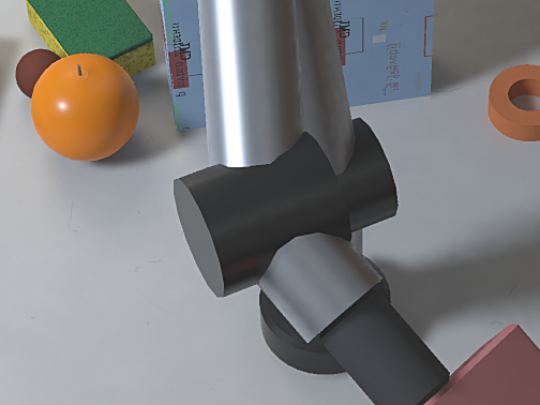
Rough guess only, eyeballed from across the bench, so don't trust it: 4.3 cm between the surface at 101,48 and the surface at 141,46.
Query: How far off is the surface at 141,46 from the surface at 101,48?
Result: 3.2 cm.
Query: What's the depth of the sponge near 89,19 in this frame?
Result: 169.1 cm.
